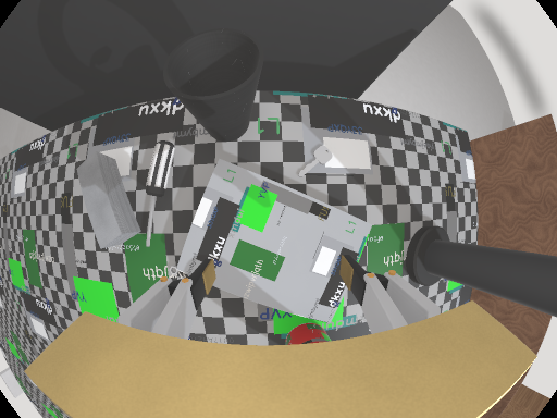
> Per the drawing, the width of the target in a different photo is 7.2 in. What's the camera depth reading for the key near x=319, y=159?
9.1 in.
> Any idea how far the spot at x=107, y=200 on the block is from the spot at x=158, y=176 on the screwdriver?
2.5 in.
